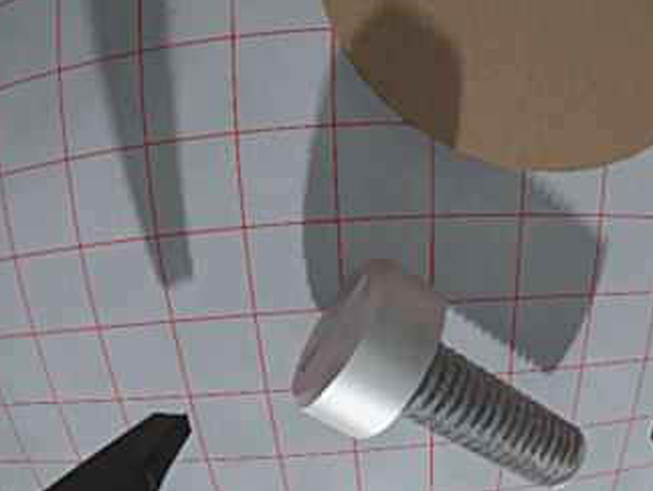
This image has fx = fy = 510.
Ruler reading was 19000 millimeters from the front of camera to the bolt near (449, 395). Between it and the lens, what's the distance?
About 84 millimeters, going by the photo. Is 19000 millimeters a typo?
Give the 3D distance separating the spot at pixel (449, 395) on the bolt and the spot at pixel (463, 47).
They're about 62 millimeters apart.
